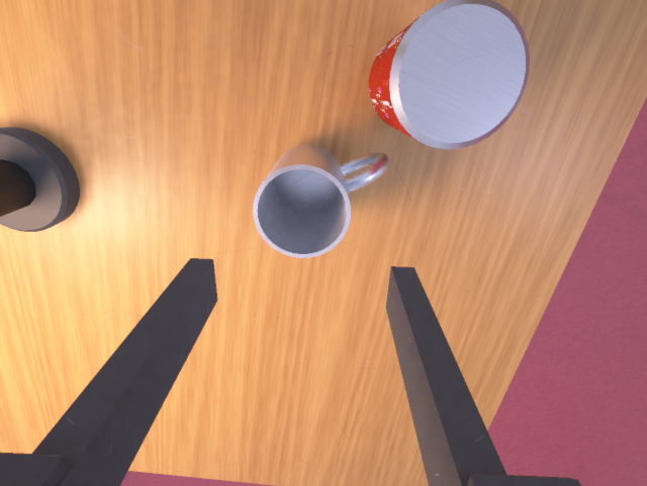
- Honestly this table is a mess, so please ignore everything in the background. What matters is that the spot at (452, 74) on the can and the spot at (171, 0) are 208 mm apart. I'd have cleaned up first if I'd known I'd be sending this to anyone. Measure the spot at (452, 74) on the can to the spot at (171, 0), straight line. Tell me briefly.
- The stated value is 208 mm.
